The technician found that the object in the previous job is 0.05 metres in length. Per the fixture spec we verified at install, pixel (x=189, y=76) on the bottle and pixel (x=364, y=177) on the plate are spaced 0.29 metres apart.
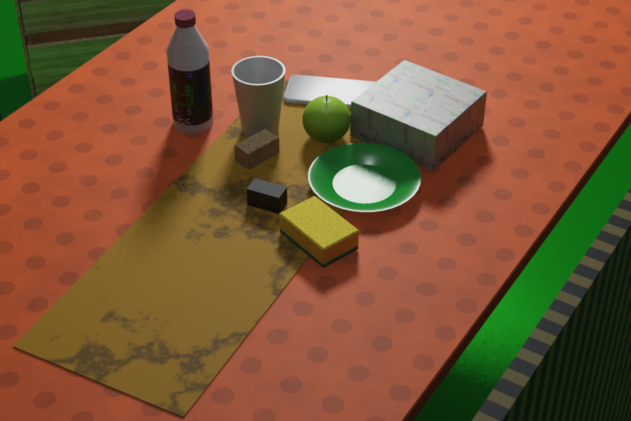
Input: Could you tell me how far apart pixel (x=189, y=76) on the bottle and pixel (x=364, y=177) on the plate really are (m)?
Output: Straight line: 0.29 metres.
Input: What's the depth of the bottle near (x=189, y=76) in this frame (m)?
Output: The camera is 1.68 metres from the bottle near (x=189, y=76).
